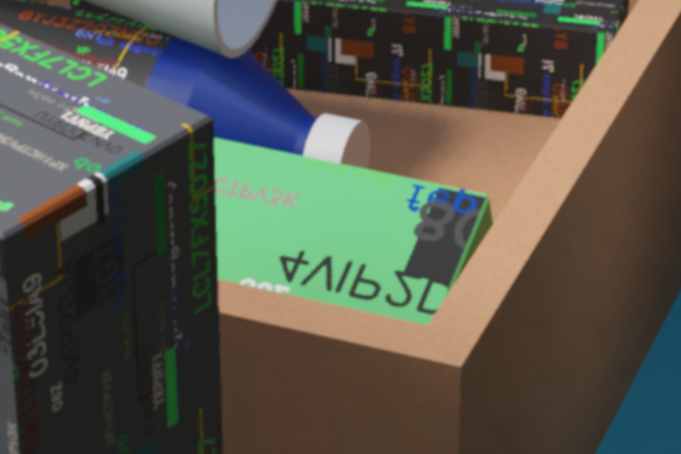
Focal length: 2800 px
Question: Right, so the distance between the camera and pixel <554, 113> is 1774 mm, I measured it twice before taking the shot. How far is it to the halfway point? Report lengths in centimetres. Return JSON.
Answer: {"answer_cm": 88.7}

